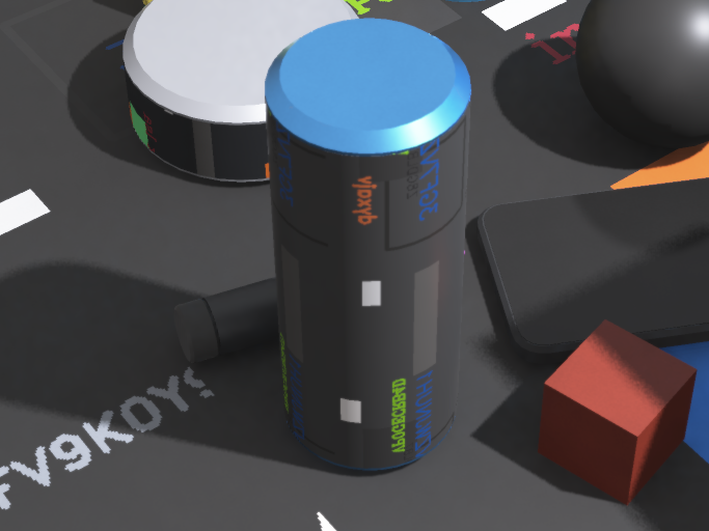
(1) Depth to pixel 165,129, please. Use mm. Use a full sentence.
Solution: Along the camera's viewing axis, pixel 165,129 is 618 millimetres out.
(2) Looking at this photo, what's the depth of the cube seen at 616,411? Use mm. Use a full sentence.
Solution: The range from the camera to the cube seen at 616,411 is 514 millimetres.
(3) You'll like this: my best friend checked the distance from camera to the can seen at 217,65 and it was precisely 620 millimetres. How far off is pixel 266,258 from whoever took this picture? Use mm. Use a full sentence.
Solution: In camera coordinates, pixel 266,258 has a depth of 604 millimetres.
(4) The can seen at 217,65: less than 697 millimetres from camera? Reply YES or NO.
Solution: YES.
